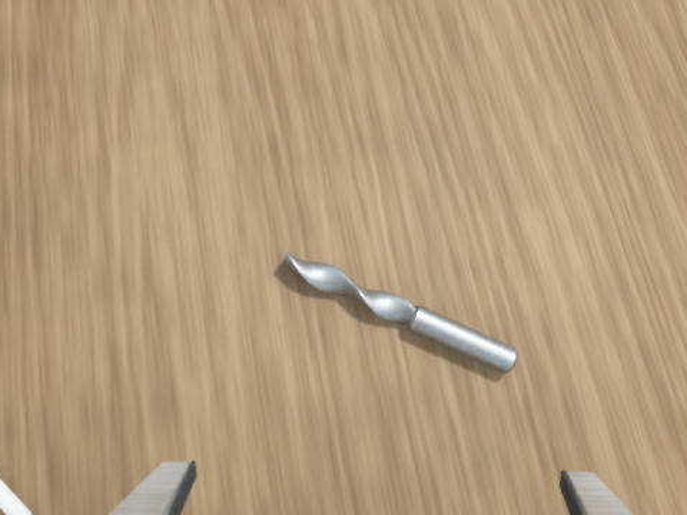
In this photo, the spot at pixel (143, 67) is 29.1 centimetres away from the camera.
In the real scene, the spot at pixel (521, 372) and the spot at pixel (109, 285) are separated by 17.2 centimetres, point to point.
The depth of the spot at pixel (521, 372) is 26.9 centimetres.
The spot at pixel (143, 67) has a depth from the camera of 29.1 centimetres.
